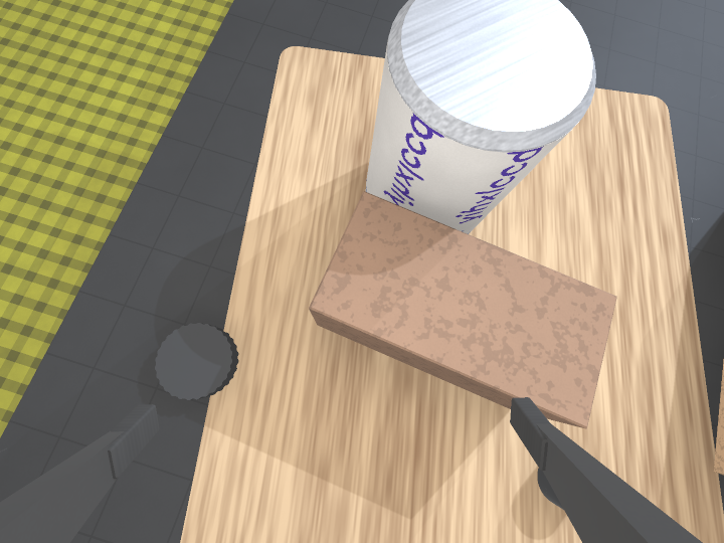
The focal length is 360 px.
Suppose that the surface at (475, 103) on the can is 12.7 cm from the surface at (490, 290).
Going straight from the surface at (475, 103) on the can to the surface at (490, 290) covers 12.7 cm.
